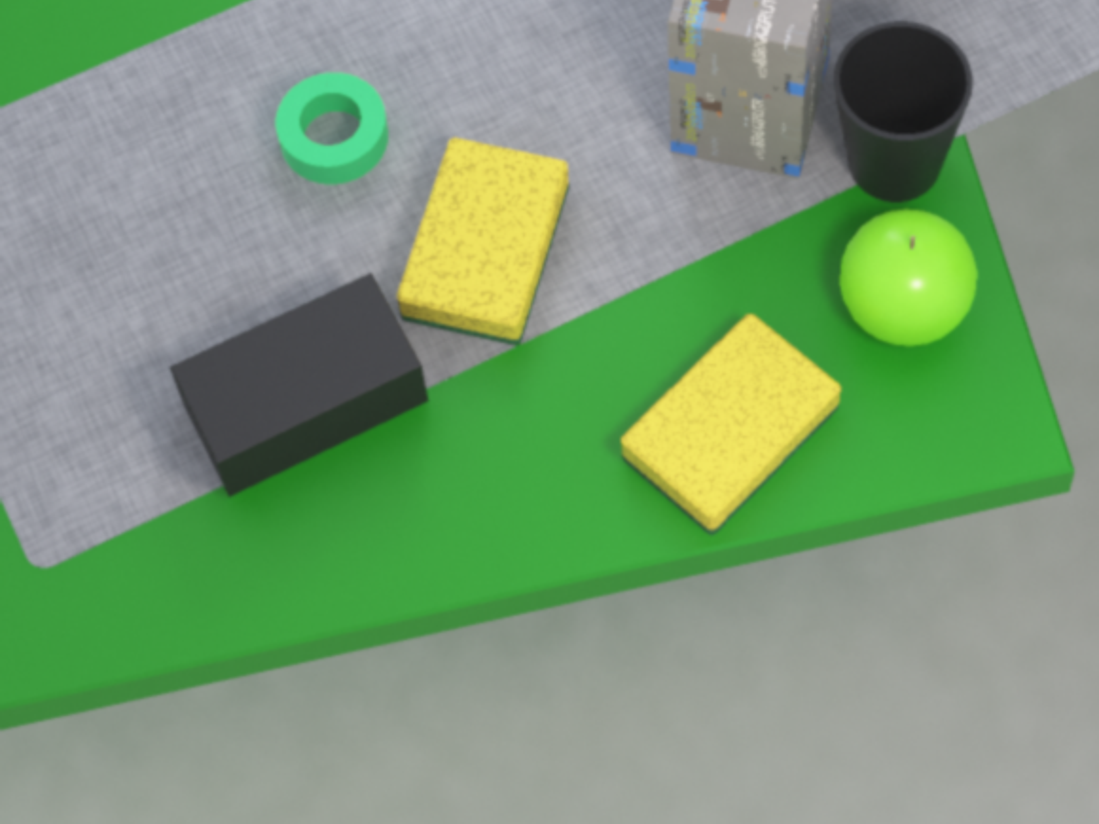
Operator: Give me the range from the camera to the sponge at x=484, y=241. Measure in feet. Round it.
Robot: Approx. 5 feet.
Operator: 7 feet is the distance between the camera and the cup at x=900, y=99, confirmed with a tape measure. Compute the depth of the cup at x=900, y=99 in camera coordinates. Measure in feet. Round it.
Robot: 7 feet.
